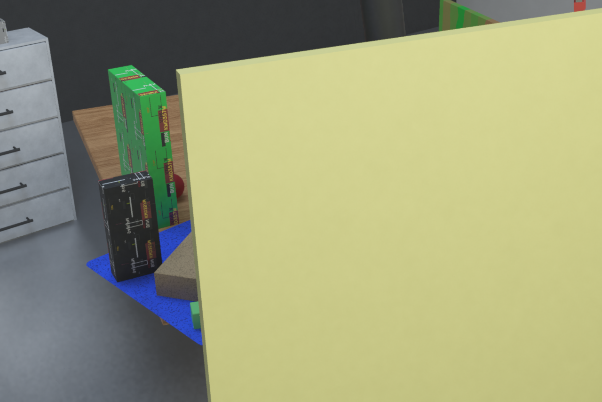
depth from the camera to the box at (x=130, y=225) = 162.8cm
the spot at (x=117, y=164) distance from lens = 214.2cm
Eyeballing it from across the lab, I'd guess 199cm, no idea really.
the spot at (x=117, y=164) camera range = 214.2cm
